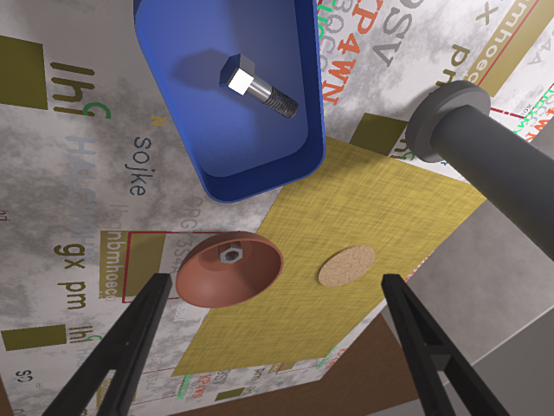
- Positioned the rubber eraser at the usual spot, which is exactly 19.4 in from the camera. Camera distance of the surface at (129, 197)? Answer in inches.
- Around 12.1 in.
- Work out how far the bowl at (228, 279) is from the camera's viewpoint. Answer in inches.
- The depth is 16.7 in.
